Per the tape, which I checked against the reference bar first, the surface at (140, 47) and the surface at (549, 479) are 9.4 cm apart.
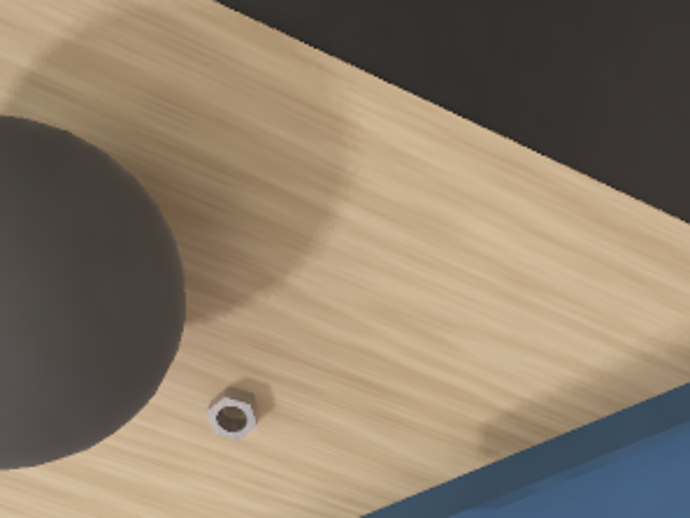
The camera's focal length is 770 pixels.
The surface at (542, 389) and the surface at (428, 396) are 2 cm apart.
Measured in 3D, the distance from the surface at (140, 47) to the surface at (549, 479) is 9.4 cm.
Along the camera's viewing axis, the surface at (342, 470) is 14.1 cm out.
